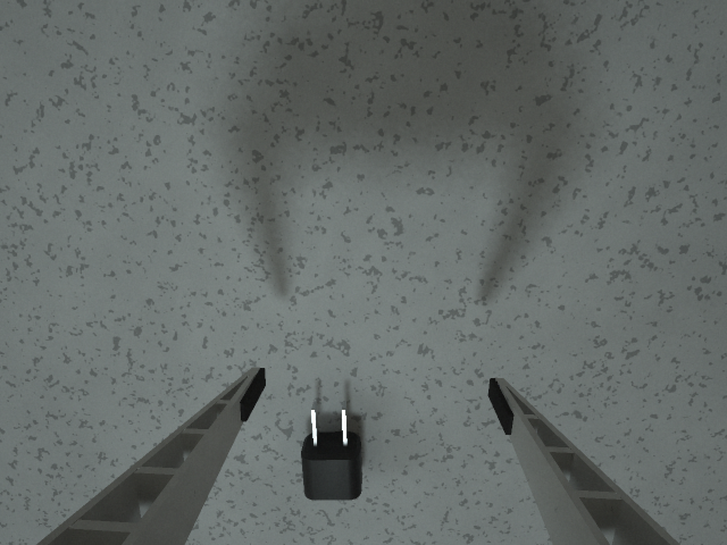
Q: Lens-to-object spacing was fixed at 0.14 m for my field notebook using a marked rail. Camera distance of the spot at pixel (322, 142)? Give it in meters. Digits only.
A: 0.151
